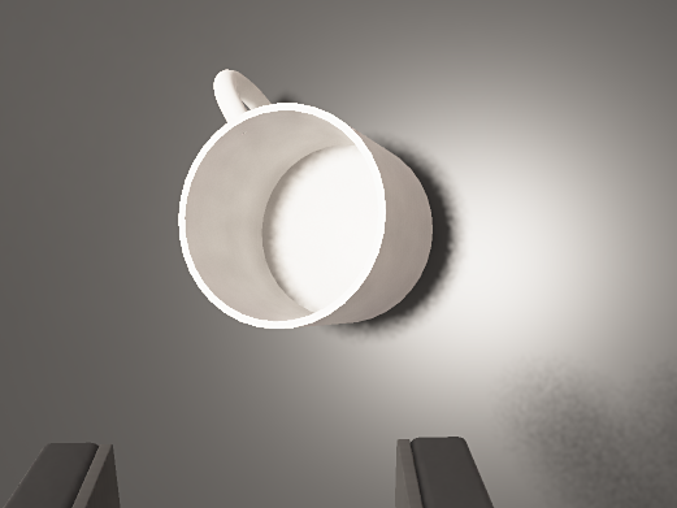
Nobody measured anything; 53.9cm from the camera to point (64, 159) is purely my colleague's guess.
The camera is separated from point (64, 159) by 44.4cm.
